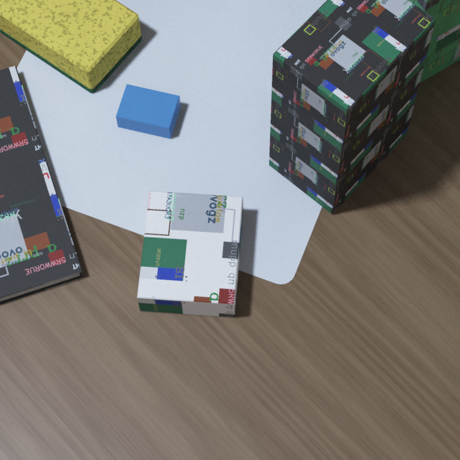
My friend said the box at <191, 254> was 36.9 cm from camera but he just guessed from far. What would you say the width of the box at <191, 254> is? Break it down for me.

Distance ≈ 92.9 cm
Edges: (142, 250), (239, 257)
Apparent span = √((239 - 142)² + (257 - 250)²) = 97 px
Focal length ≈ 1250 px
Physical span = distance × apparent span / focal length = 92.9 × 97 / 1250 = 7.2 cm
